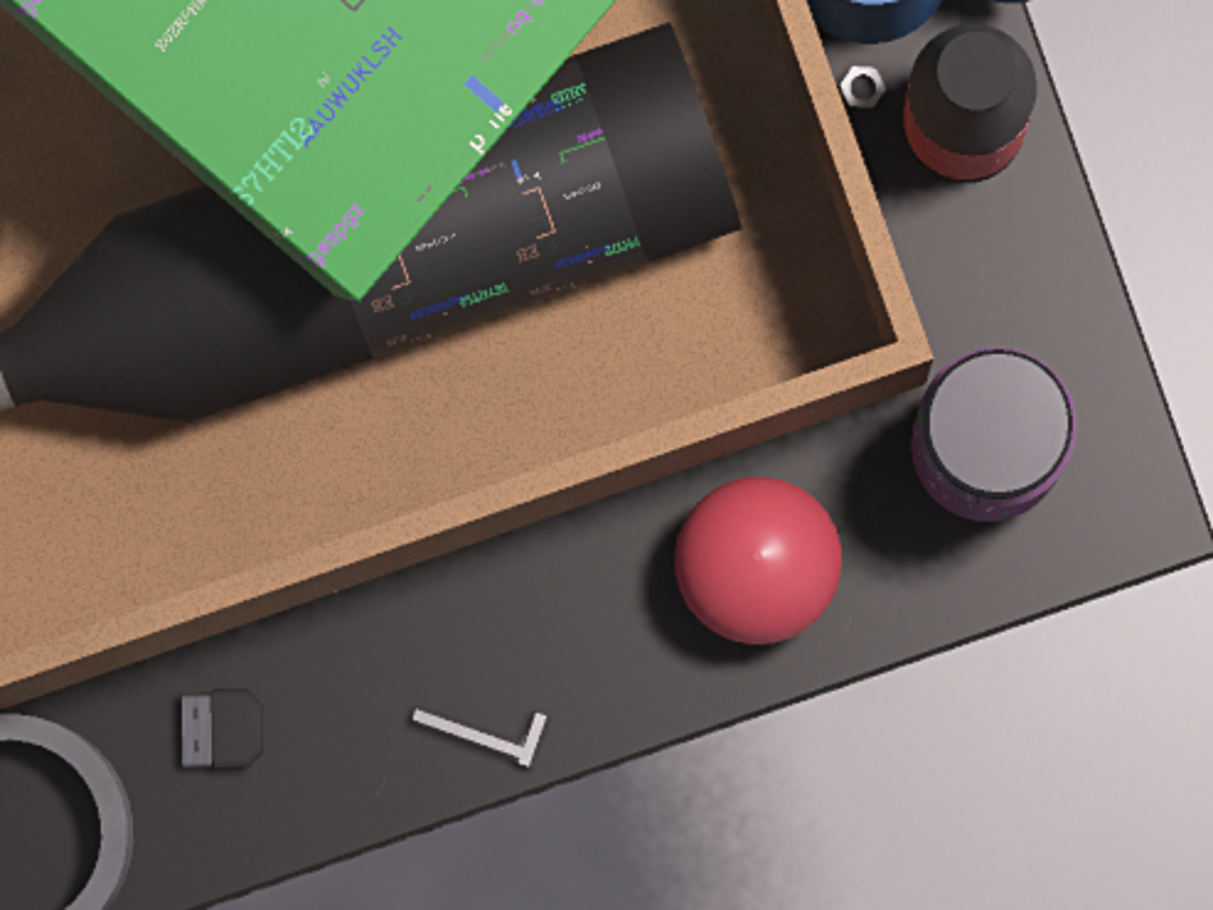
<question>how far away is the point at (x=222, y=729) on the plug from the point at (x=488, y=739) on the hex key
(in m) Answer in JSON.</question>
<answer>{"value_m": 0.11}</answer>
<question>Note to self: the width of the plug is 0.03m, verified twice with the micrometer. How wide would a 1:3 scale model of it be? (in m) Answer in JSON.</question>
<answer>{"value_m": 0.01}</answer>
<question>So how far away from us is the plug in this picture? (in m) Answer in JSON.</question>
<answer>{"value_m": 2.28}</answer>
